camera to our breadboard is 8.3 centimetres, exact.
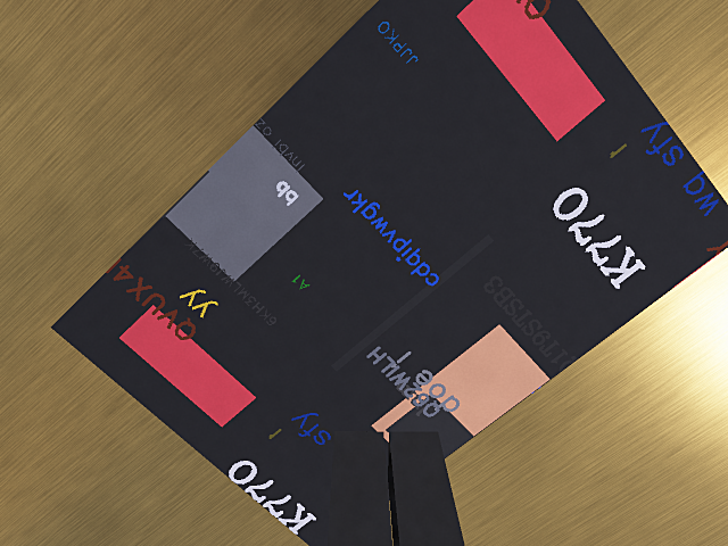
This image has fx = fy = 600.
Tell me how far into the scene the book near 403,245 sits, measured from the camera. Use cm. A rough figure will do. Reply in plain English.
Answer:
About 22 centimetres from the camera.
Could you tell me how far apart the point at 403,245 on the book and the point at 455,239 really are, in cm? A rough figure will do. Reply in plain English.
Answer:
I get 2 centimetres.
